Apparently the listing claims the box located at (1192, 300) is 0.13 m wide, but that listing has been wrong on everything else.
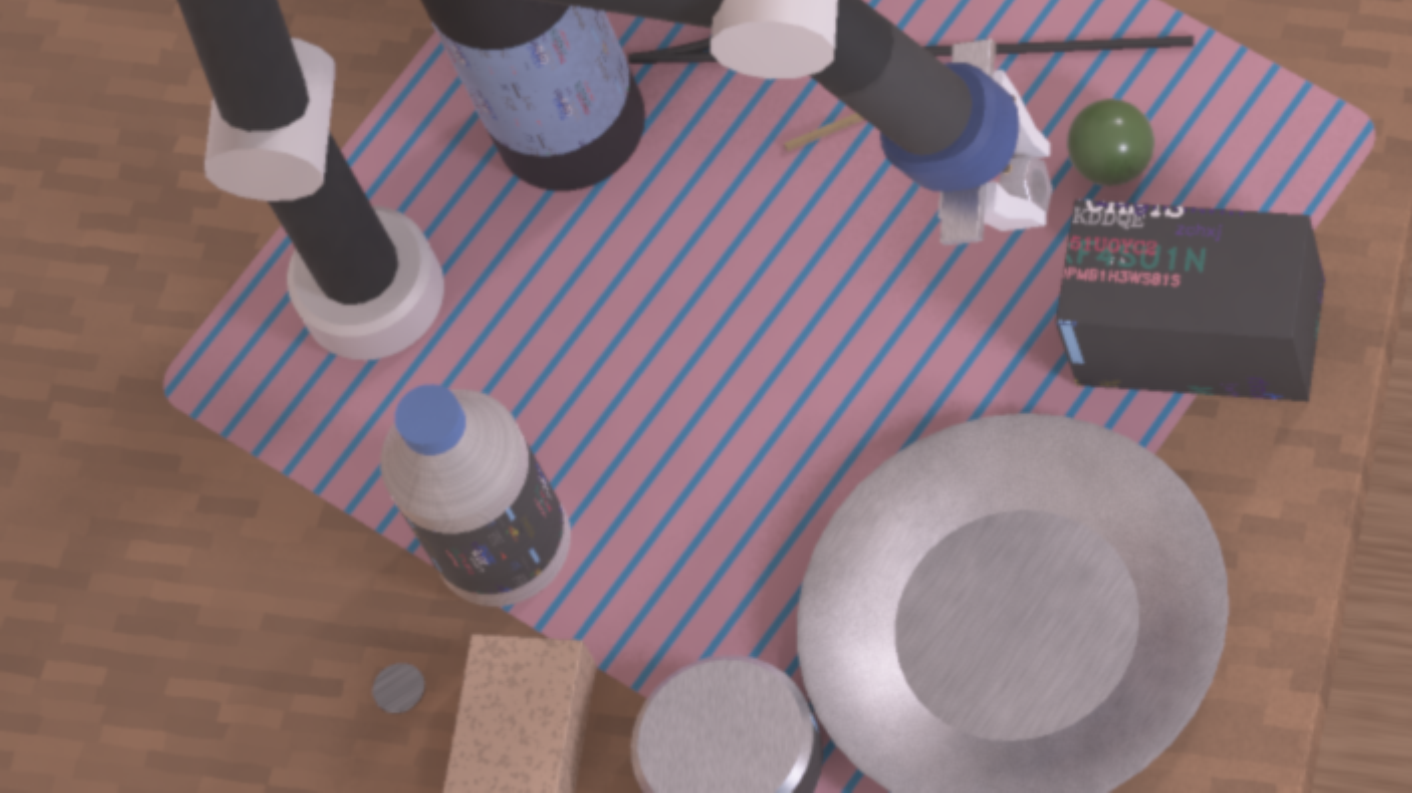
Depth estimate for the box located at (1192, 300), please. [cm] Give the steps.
Physical size ≈ 12.2 cm
Endpoints: (1061, 291), (1320, 309)
Apparent size = √((1320 - 1061)² + (309 - 291)²) = 260 px
Focal length ≈ 5690 px
Distance from the camera = focal length × physical size / apparent size = 5690 × 12.2 / 260 = 267.0 cm
